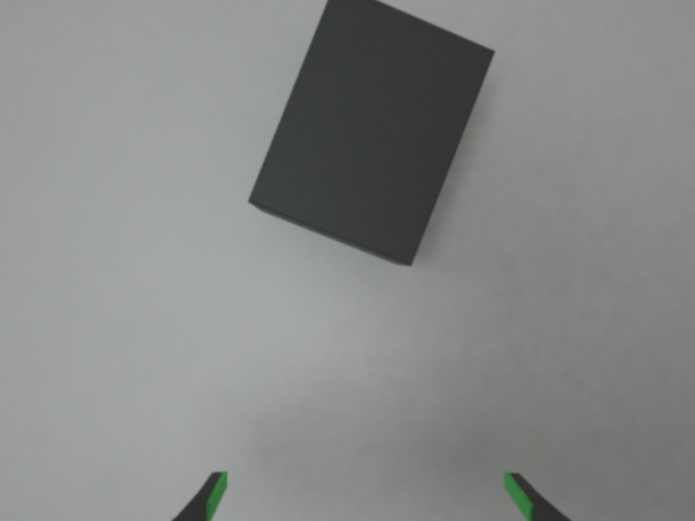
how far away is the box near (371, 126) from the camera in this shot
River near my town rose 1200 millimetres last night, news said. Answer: ~126 millimetres.
